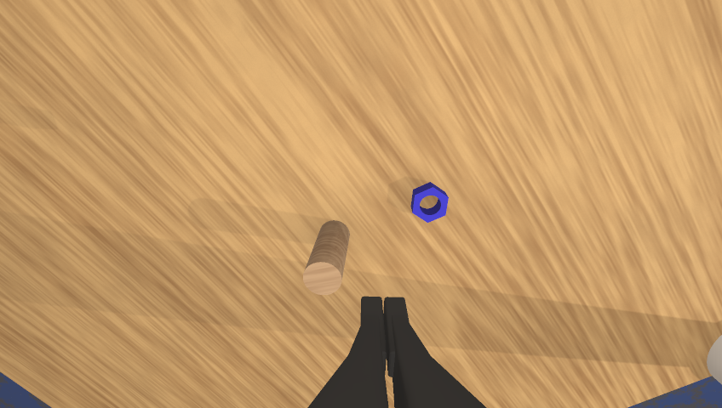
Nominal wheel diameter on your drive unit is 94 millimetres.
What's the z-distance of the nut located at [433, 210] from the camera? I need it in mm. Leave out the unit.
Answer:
254
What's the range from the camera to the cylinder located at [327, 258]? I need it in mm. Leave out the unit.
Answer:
211
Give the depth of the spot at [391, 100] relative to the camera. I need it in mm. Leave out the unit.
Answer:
232
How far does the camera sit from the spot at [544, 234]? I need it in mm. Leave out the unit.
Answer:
264
